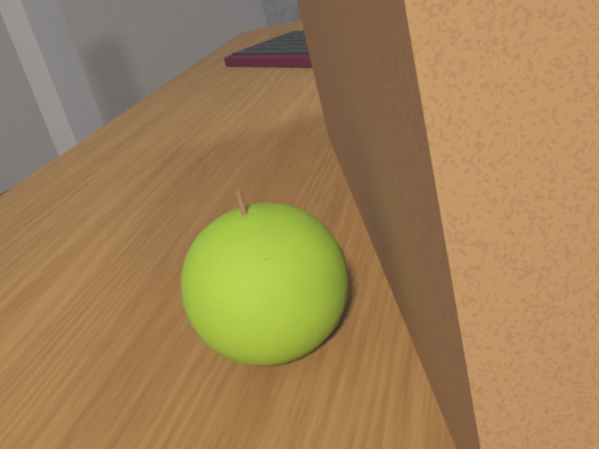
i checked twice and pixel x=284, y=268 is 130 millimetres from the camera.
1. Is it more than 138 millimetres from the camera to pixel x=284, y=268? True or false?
false
